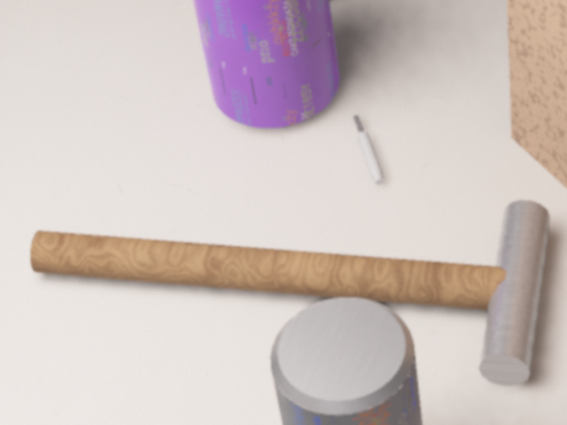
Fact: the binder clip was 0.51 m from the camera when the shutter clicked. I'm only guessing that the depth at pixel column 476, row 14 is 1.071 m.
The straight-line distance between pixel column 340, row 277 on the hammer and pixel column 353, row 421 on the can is 0.183 m.
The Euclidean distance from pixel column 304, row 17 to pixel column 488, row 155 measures 0.138 m.
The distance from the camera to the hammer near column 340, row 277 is 0.914 m.
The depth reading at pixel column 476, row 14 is 1.08 m.
